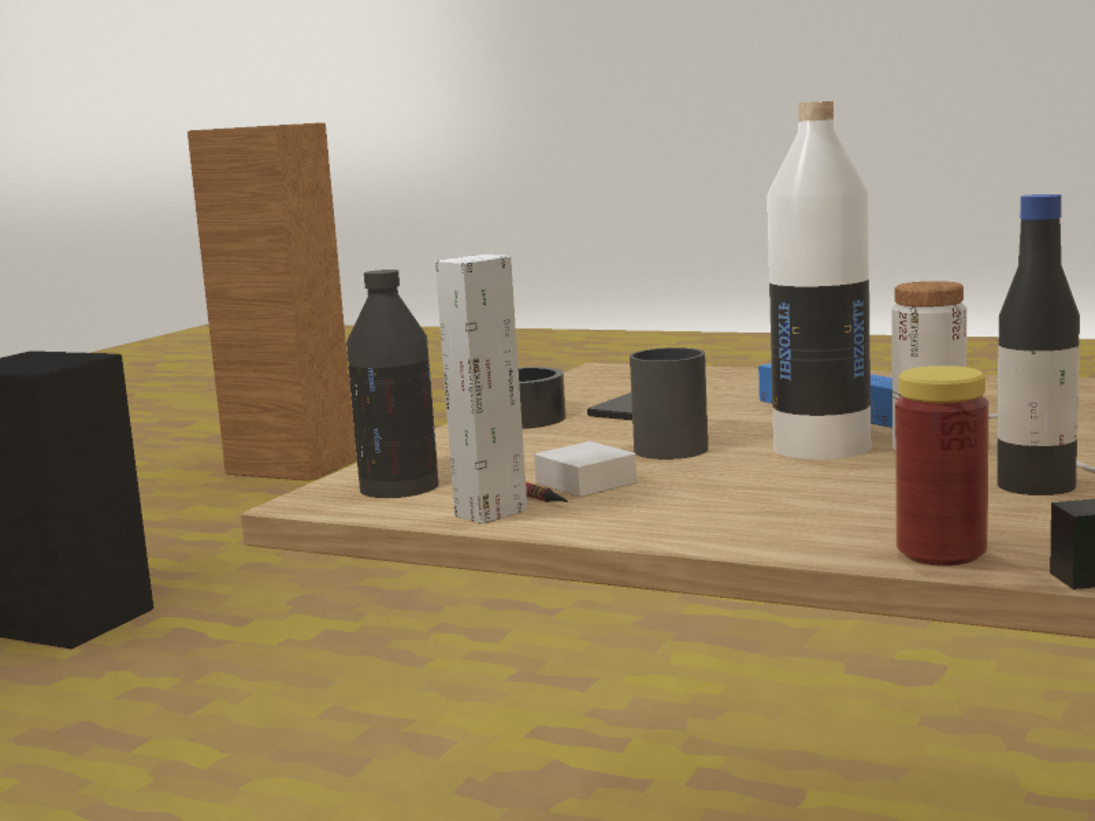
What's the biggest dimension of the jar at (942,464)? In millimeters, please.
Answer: 134 mm
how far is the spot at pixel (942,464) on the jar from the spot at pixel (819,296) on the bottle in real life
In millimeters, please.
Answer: 314 mm
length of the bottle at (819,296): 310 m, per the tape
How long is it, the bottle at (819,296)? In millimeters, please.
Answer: It looks closer to 312 mm, so I'd double-check that 310 m.
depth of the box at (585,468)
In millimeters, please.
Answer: 1154 mm
